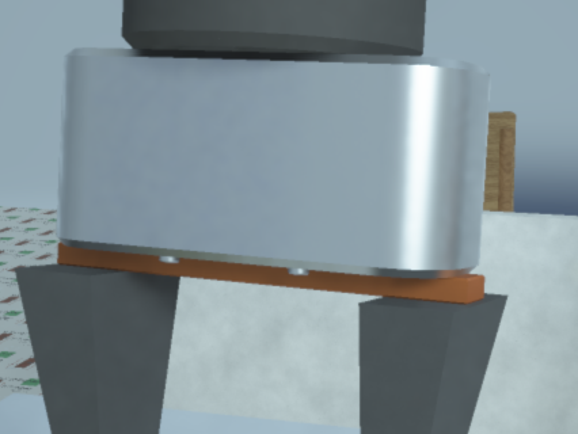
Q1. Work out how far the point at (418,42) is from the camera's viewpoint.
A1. 308 mm.

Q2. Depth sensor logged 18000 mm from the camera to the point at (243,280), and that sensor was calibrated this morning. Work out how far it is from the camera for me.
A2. Roughly 318 mm. The 18000 mm figure must have the wrong number or unit.

